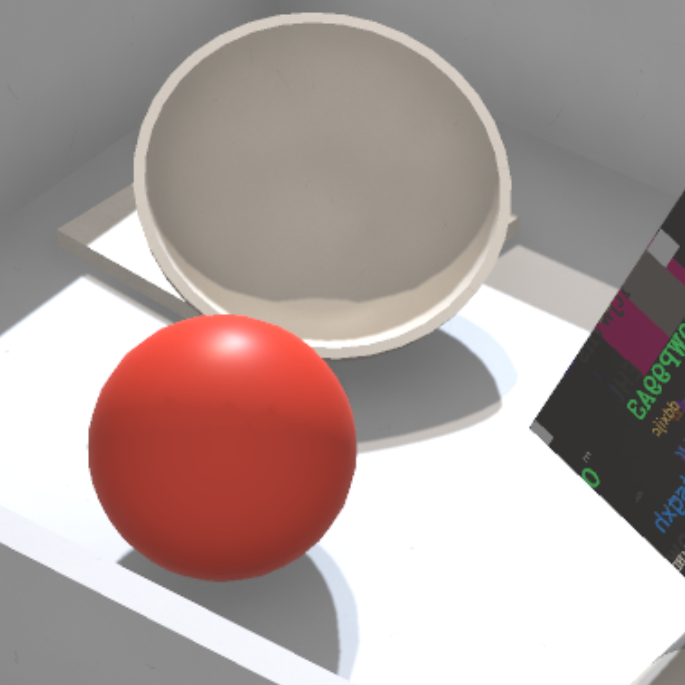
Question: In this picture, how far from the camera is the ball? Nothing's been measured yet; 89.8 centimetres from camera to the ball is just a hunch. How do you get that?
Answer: True size ≈ 6.5 cm
Edge pixels: (89, 448), (355, 448)
Size in the image = 355 − 89 = 266 px
Focal length ≈ 4450 px
Distance = focal length × true size ÷ size in the image = 4450 × 6.5 ÷ 266 = 108.7 cm
